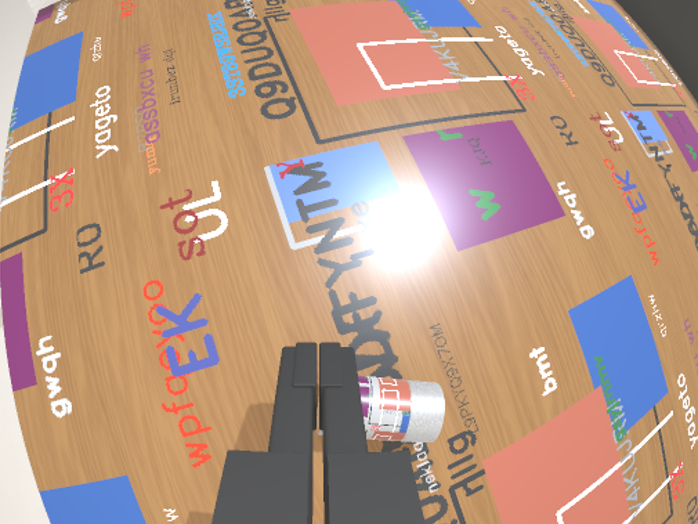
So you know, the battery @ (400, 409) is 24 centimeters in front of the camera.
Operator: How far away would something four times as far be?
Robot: 96 centimeters.
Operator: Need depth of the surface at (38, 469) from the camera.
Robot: 21.5 centimeters.
